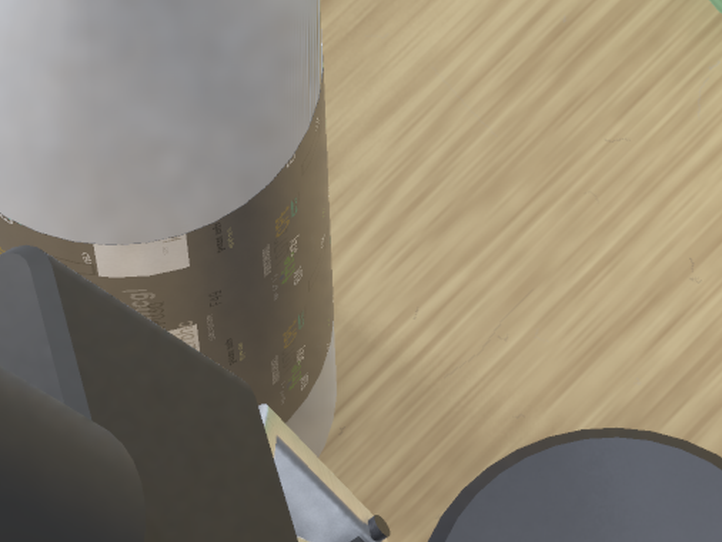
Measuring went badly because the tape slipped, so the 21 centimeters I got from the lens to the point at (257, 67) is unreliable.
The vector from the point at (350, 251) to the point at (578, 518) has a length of 10 centimeters.
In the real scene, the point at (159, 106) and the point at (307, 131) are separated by 5.4 centimeters, point to point.
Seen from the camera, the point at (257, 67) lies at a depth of 67.2 centimeters.
